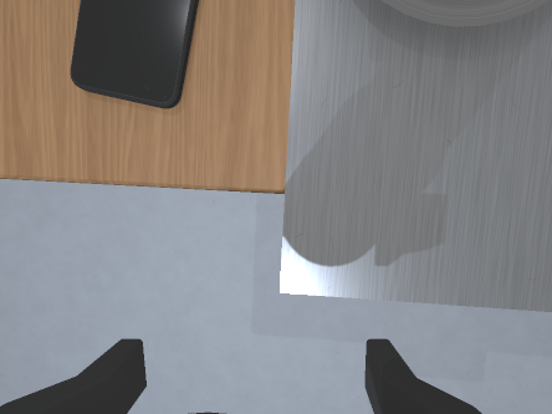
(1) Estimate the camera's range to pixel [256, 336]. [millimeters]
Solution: 970 mm
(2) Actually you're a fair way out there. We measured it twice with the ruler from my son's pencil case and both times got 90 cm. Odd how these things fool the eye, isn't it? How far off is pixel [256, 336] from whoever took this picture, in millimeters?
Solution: 900 mm
